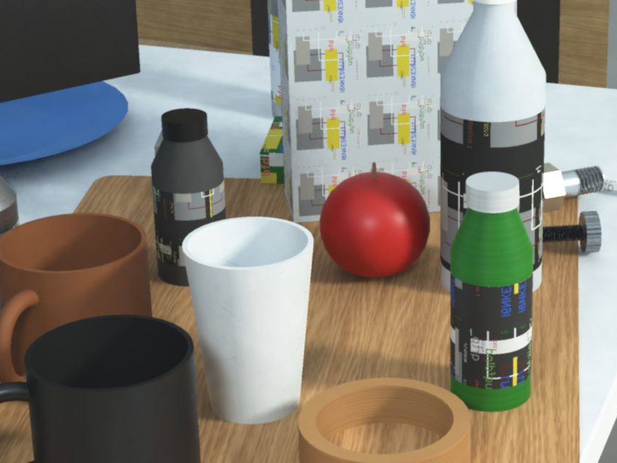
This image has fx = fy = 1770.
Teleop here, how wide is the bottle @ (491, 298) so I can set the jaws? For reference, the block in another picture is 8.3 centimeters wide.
4.6 centimeters

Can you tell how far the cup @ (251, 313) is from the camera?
97.8 centimeters

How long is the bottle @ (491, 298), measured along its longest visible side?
14 centimeters

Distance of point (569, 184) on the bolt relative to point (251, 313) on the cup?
38.6 centimeters

